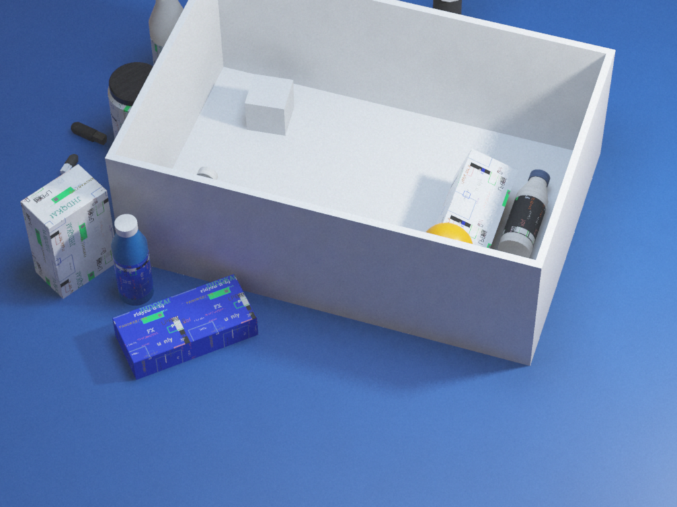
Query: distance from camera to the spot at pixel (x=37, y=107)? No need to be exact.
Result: The depth is 3 m.
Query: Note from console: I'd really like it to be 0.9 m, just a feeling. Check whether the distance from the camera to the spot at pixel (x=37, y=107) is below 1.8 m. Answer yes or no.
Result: No.
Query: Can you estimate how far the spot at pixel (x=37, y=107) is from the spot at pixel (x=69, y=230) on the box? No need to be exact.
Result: About 0.4 m.
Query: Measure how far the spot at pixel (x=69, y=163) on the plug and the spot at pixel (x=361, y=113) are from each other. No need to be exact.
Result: I'd say 0.4 m.
